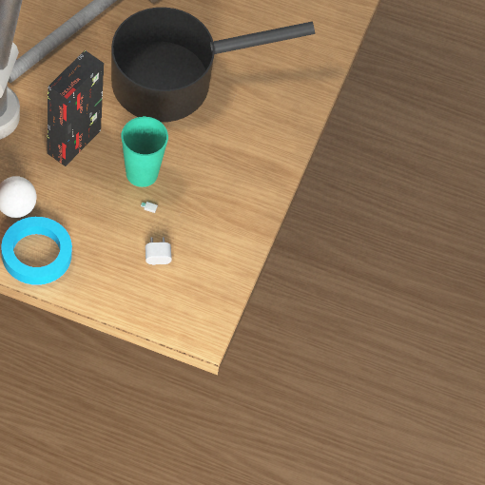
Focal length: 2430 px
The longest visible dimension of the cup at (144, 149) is 0.12 m.
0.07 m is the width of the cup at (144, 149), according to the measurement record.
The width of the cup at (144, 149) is 0.07 m.
